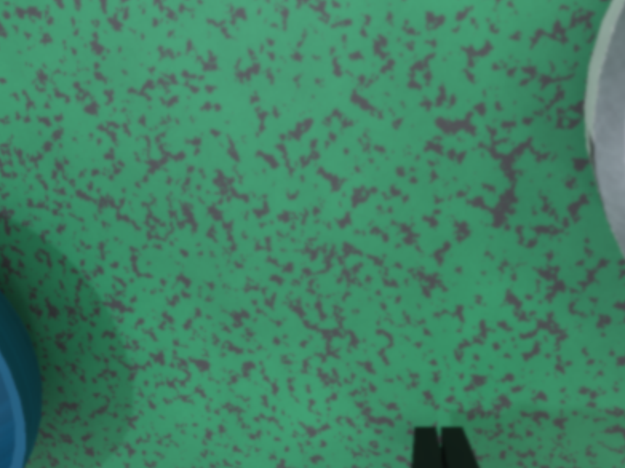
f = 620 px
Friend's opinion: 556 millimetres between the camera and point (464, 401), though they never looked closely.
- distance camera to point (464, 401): 146 millimetres
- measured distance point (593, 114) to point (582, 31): 32 millimetres
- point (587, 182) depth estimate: 121 millimetres
